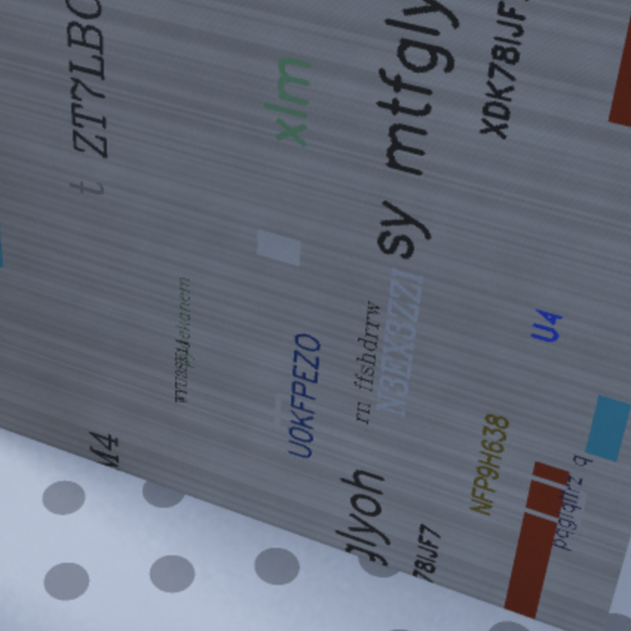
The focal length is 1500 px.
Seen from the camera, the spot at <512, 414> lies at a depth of 36 centimeters.
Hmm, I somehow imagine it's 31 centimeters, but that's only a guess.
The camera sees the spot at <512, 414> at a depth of 36 centimeters.
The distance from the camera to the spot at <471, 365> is 36 centimeters.
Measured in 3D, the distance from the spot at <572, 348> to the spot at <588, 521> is 6 centimeters.
